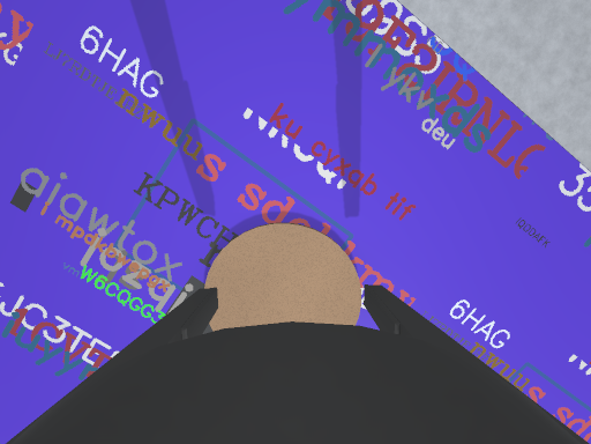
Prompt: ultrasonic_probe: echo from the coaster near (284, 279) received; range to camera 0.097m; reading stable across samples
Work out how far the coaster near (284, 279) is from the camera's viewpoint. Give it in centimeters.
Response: 9.7 centimeters

